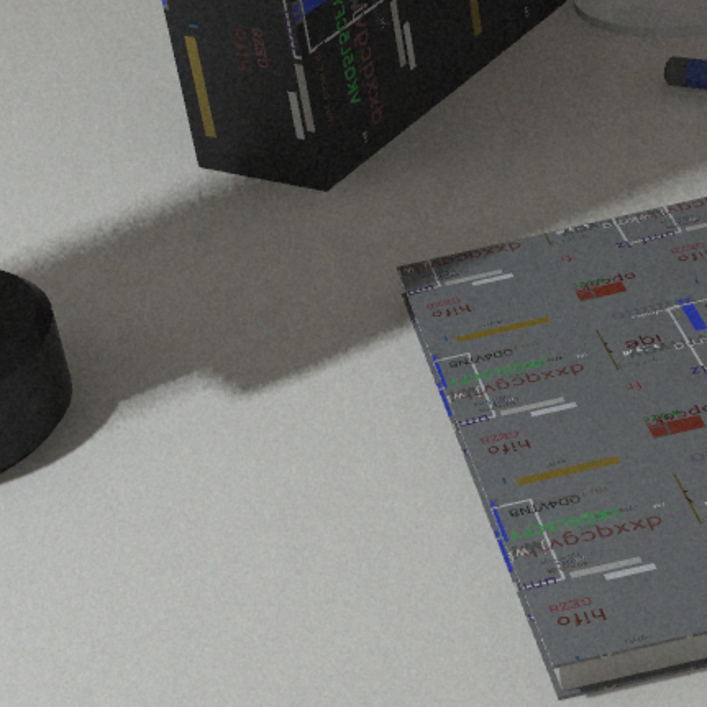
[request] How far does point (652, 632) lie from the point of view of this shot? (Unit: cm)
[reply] About 52 centimetres.
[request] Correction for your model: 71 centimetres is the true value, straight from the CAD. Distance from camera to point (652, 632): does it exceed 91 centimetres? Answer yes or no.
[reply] No.
